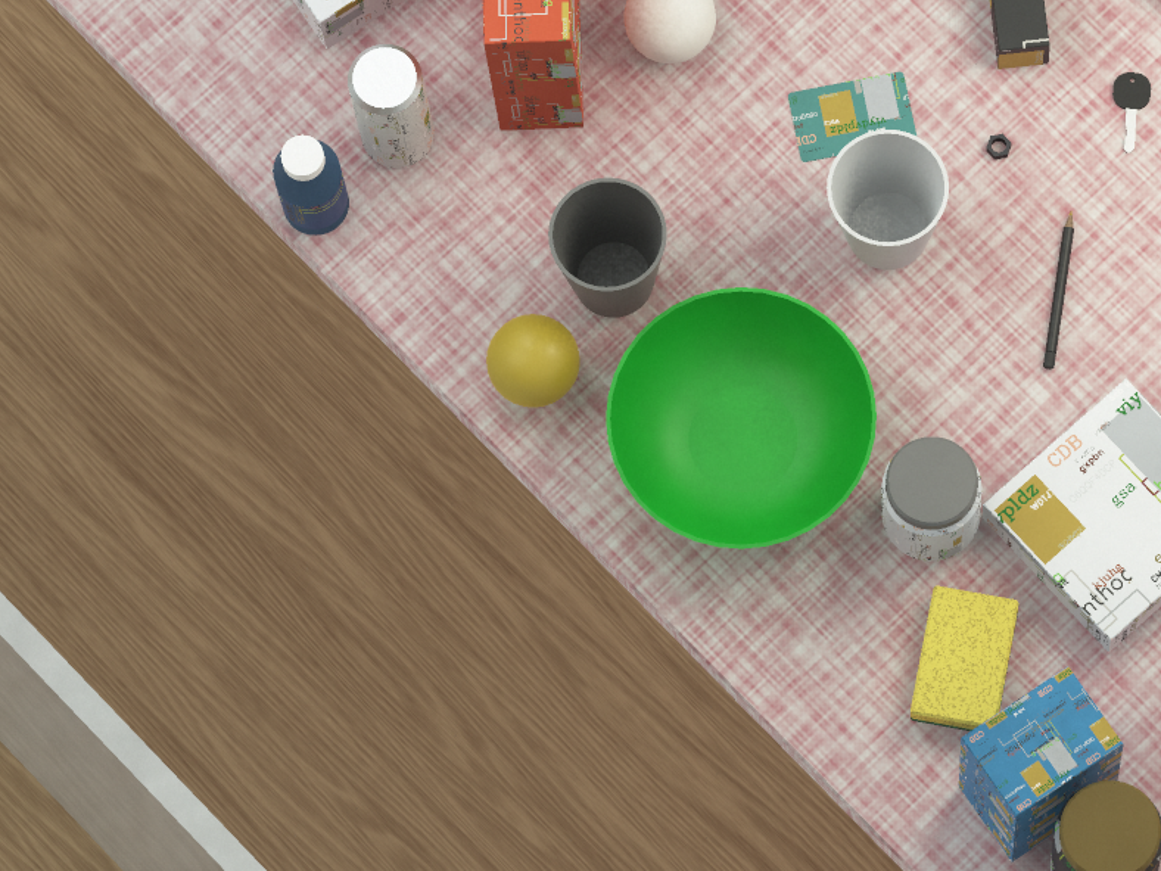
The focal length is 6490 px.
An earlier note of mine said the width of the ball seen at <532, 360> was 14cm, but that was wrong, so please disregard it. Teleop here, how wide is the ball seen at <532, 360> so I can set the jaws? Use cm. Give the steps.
Depth ≈ 460.1 cm
Endpoints: (500, 393), (565, 328)
Span in pixels = √((565 − 500)² + (393 − 328)²) = 92 px
Physical span = depth × span in pixels / focal length = 460.1 × 92 / 6490 = 6.5 cm
